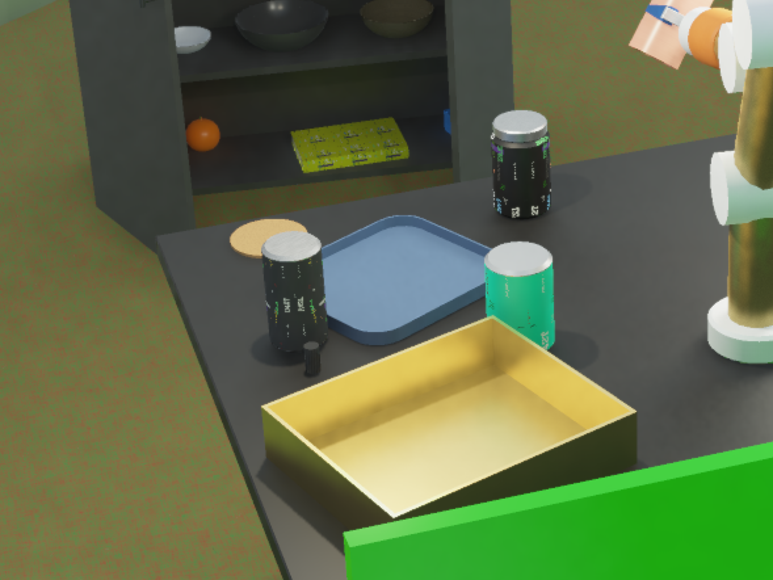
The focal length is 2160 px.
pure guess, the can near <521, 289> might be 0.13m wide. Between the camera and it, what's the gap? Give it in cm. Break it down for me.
Real size ≈ 7.3 cm
Edges: (486, 297), (553, 295)
Size in pixels = sqrt((553 - 486)^2 + (297 - 295)^2) = 67 px
Depth = focal length * real size / size in pixels = 2160 * 7.3 / 67 = 235.3 cm
